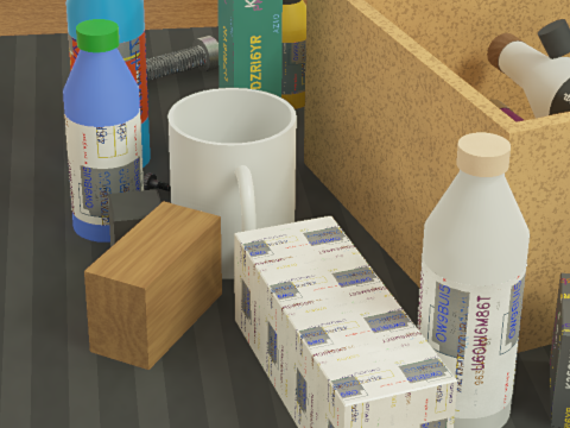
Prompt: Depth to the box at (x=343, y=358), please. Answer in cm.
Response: 84.9 cm

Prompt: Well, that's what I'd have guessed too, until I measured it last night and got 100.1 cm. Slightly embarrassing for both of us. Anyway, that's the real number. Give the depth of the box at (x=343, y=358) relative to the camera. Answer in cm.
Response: 100.1 cm

